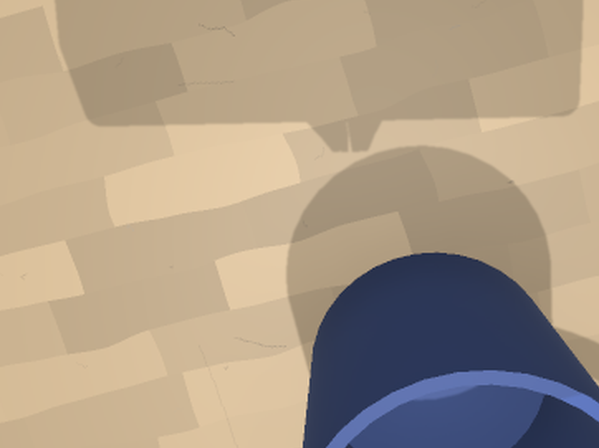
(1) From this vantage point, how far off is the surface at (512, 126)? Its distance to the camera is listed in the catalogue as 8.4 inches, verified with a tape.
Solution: I'll go with the given 8.4 inches.
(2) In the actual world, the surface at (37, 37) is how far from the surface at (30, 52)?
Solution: Straight line: 0.2 inches.
